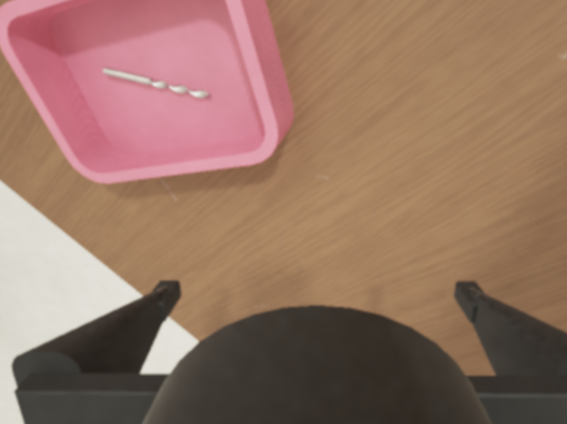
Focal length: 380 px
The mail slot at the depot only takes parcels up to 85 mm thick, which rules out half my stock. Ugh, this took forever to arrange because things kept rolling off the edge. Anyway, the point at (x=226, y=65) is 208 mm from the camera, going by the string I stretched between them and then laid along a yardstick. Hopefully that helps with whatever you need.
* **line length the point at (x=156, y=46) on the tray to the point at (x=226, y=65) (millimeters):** 42
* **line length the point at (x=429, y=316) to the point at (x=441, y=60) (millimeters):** 180
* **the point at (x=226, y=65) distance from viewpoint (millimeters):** 208
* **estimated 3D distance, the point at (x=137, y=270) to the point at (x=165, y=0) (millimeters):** 219
